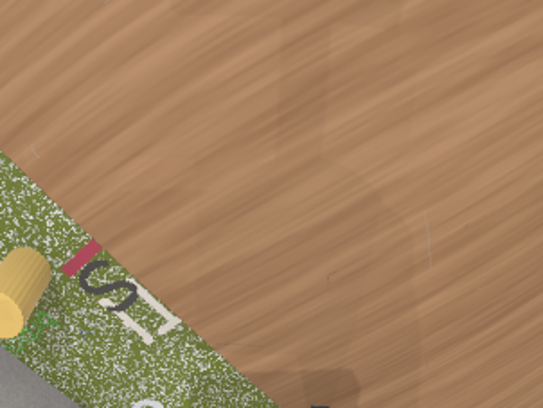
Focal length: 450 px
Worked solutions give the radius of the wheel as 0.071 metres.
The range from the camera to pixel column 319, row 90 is 0.143 metres.
